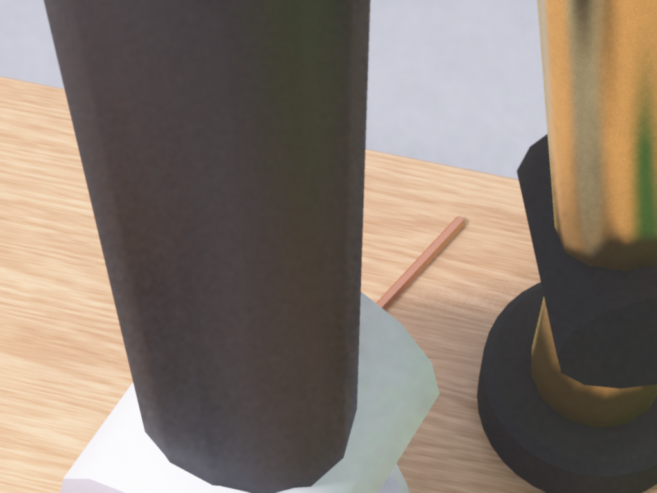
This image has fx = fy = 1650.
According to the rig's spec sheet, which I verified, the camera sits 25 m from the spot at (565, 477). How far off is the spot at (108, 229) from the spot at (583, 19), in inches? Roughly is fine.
roughly 5in
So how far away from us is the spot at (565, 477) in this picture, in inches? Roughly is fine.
About 25in, going by the photo. Is 25 m a typo?
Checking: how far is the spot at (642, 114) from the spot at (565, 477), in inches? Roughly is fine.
roughly 9in
